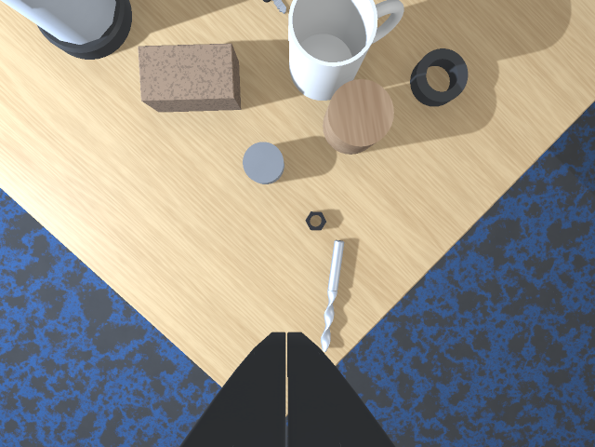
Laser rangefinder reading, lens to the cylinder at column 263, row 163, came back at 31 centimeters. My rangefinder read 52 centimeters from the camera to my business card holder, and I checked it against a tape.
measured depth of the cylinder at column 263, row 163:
31 centimeters.
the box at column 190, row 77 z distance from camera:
29 centimeters.
